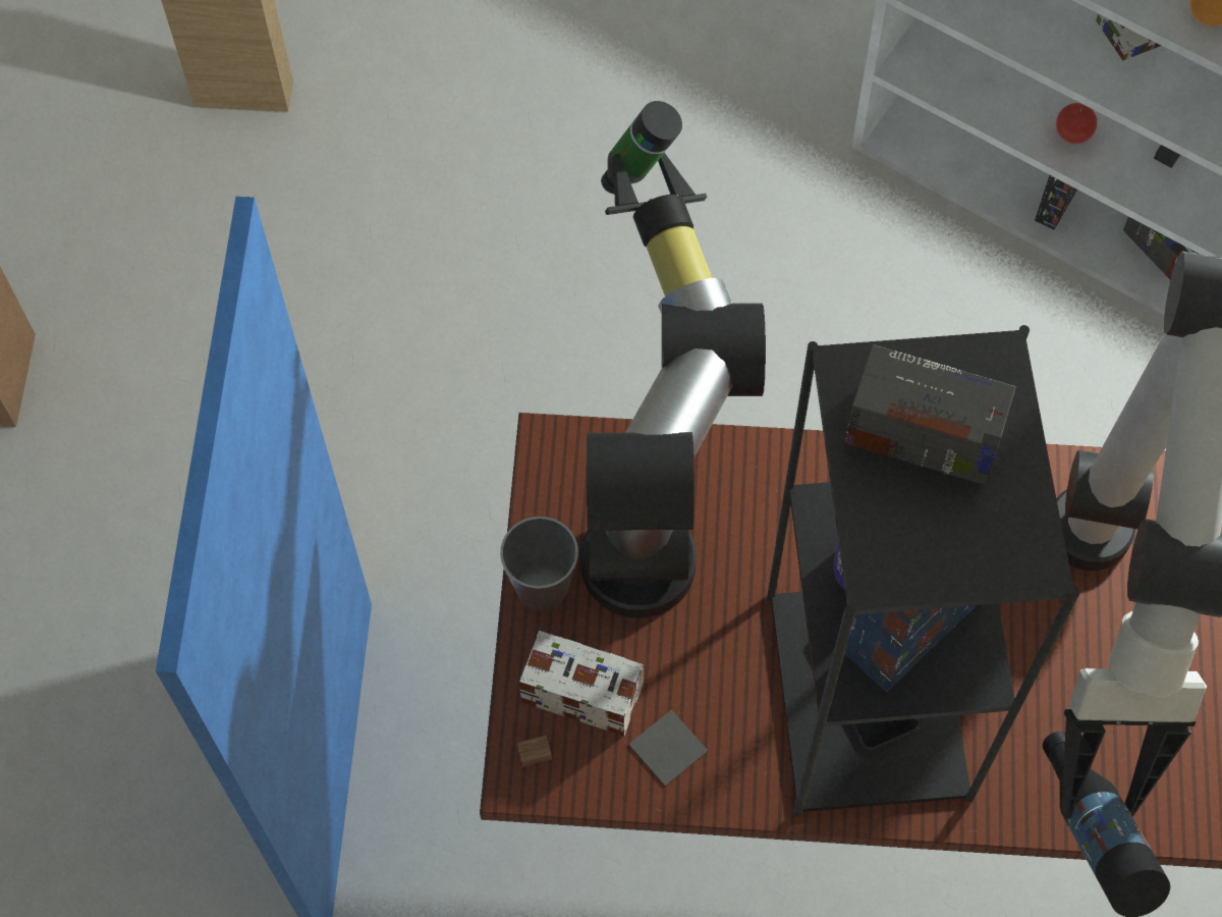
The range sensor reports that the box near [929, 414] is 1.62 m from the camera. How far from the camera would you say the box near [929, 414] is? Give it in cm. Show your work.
Depth = 162.0 cm (your figure)
Answer: 162.0 cm
